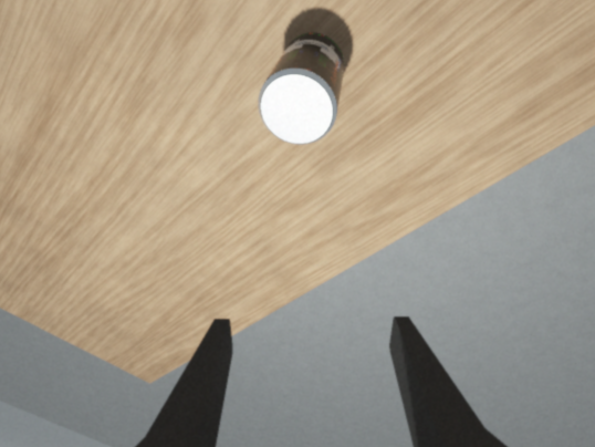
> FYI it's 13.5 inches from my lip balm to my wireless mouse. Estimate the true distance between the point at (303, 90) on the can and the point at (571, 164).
About 58.4 inches apart.
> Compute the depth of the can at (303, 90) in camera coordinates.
Depth: 11.6 inches.
